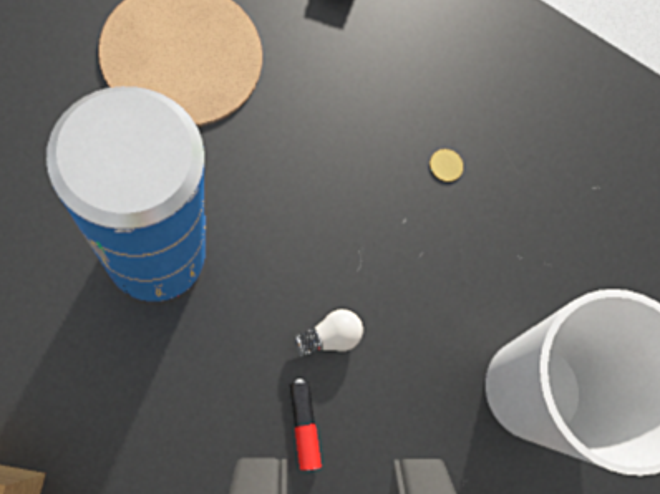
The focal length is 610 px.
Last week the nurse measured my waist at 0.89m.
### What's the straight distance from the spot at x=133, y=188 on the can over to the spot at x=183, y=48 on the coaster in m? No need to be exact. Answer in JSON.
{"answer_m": 0.19}

